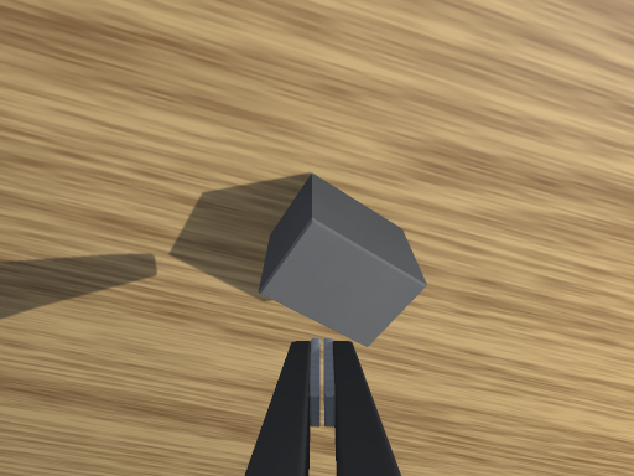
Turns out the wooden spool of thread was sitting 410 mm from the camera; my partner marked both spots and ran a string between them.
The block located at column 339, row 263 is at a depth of 130 mm.
